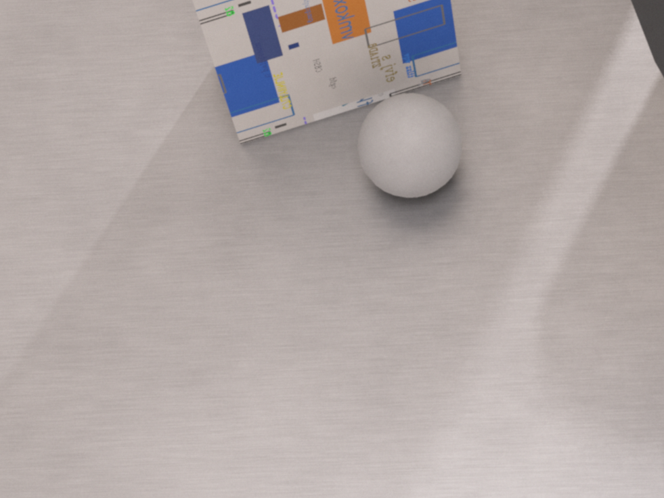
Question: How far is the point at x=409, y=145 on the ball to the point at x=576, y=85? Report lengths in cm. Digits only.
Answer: 8.5

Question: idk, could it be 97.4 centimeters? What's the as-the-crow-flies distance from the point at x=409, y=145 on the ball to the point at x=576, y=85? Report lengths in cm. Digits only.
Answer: 8.5

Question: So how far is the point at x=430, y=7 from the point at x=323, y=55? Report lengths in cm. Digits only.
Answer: 4.5

